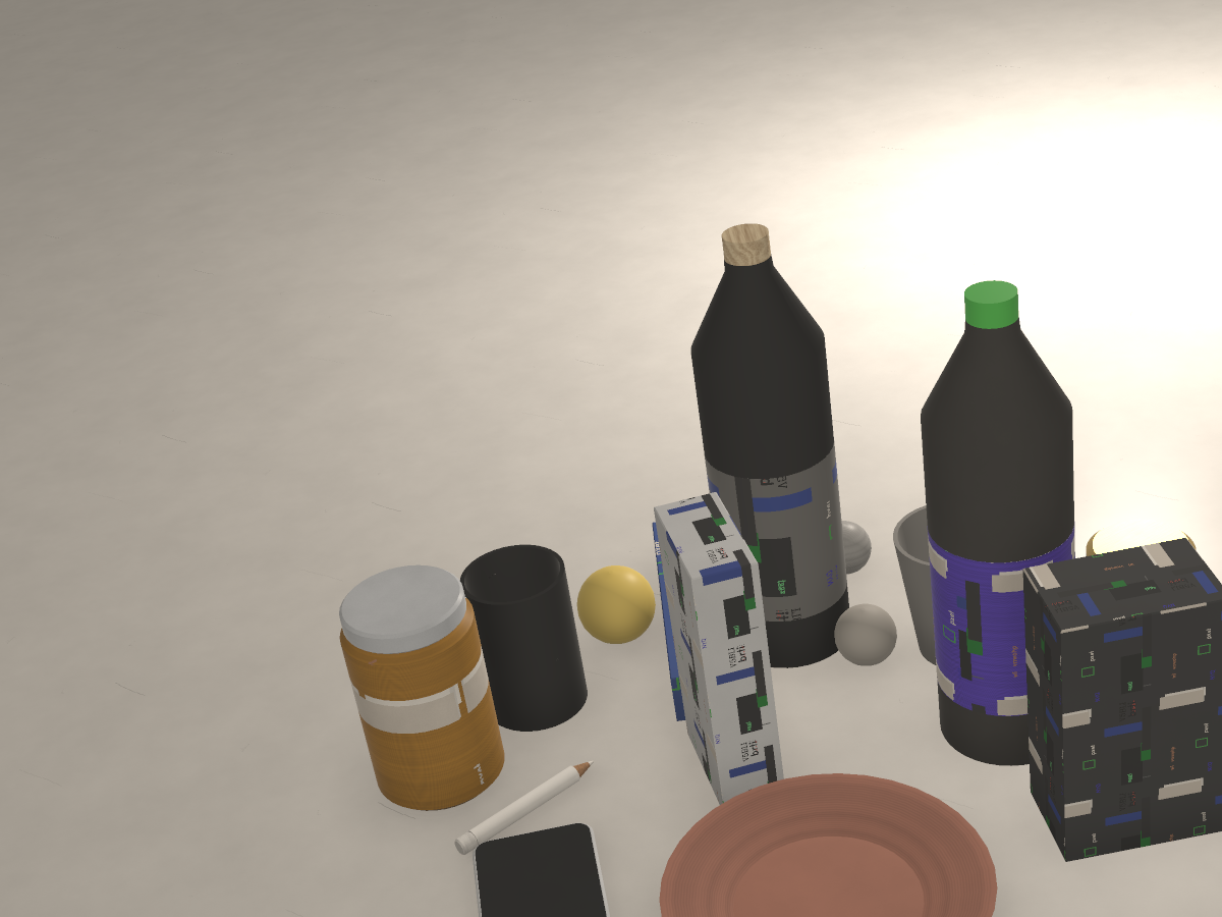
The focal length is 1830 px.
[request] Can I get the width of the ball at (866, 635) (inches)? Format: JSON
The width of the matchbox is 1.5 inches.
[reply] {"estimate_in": 1.7}
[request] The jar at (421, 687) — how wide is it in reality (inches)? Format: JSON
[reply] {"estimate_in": 3.3}
